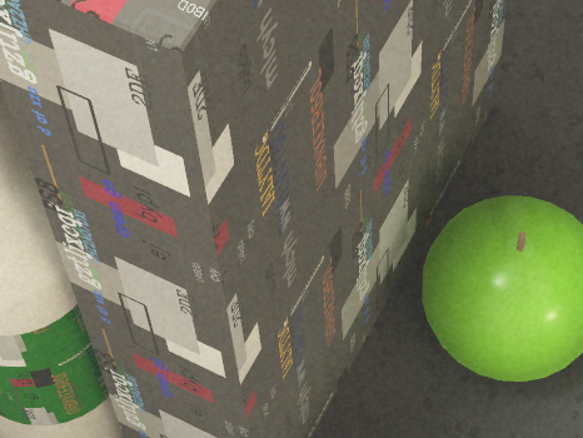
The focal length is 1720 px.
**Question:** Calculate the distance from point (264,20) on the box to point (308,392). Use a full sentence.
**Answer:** The straight-line distance between point (264,20) on the box and point (308,392) is 9.2 in.

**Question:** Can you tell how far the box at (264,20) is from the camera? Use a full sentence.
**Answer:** The distance from the camera to the box at (264,20) is 16 in.

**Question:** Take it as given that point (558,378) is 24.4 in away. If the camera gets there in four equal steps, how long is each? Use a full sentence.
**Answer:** That comes to 6.1 in.

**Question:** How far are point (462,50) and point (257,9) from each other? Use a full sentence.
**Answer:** From point (462,50) to point (257,9) it is 8.6 in.

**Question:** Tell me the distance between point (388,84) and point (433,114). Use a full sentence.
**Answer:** The 3D distance between point (388,84) and point (433,114) comes to 3 in.

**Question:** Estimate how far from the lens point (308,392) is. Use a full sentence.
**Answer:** Point (308,392) sits 22.8 in from the camera.

